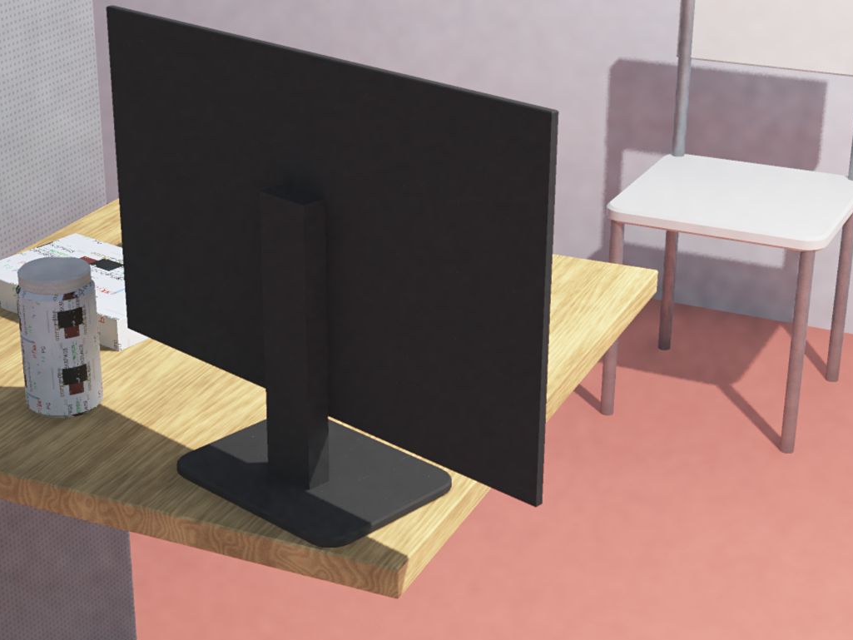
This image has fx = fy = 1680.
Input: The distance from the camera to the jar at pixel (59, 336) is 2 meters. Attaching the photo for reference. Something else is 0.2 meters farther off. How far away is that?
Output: That comes to 2.2 meters.
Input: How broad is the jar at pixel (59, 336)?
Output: Edge to edge, the jar at pixel (59, 336) spans 0.09 meters.
